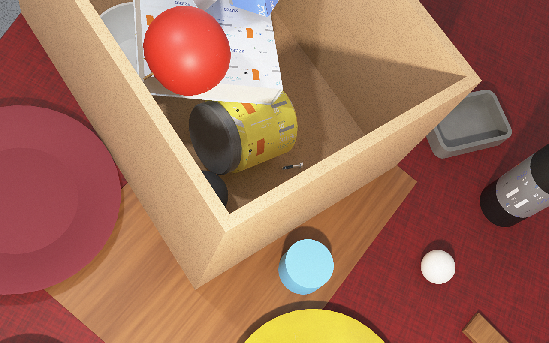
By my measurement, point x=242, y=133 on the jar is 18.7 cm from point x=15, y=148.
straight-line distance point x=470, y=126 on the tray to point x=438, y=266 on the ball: 16.3 cm
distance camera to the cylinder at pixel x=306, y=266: 53.1 cm
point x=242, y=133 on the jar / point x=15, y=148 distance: 18.7 cm
